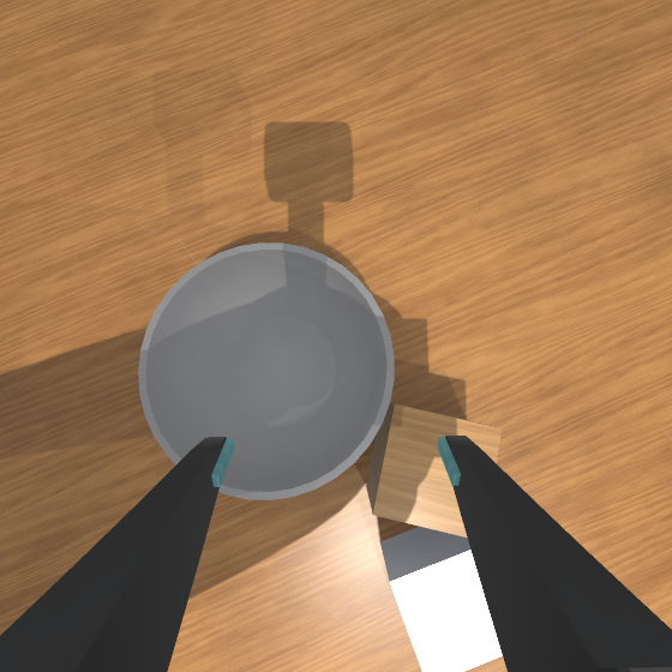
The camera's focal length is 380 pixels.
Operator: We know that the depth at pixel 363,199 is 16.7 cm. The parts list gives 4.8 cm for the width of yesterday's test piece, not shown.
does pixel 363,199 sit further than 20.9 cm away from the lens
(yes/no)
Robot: no
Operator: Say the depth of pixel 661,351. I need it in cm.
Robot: 15.5 cm
